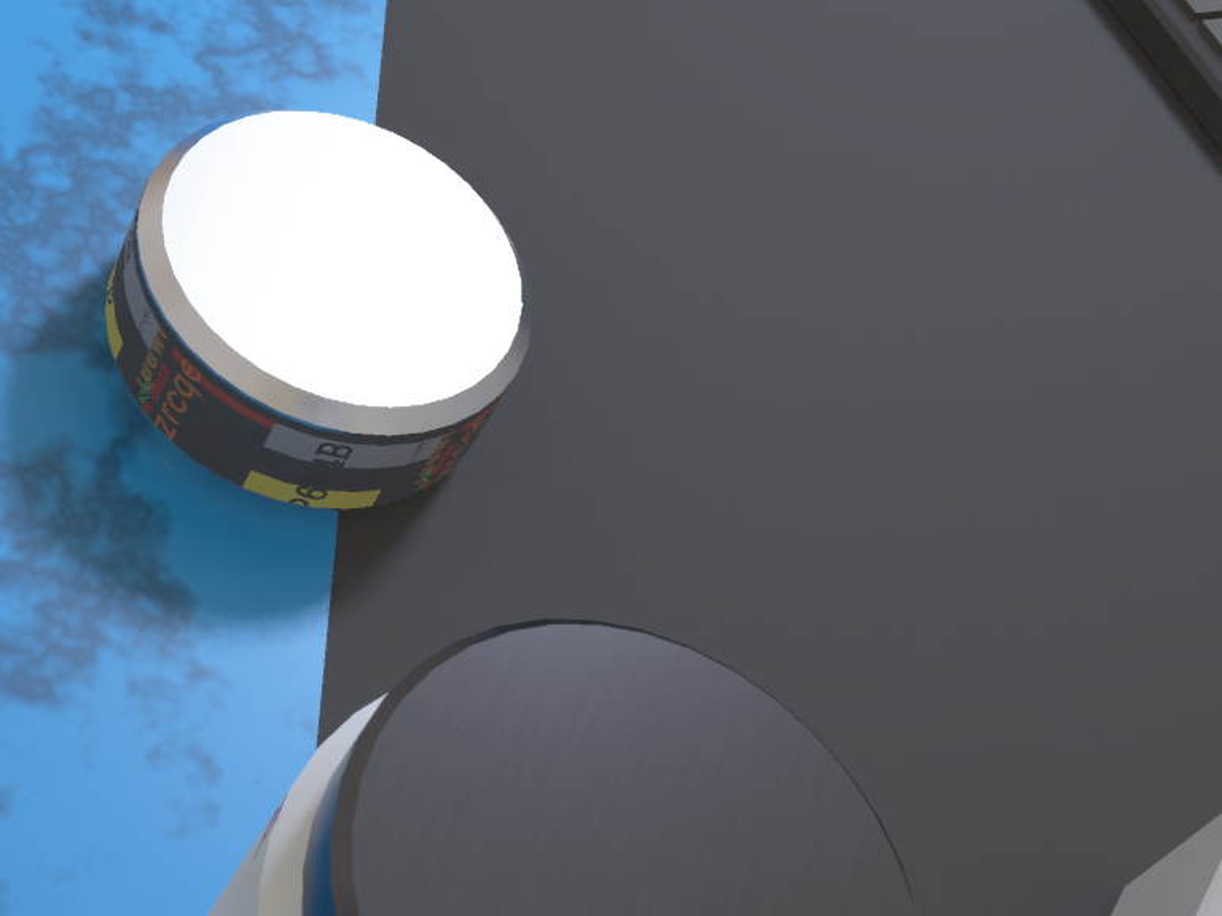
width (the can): 0.082 meters
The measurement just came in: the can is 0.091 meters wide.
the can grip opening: 0.091 meters
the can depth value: 0.503 meters
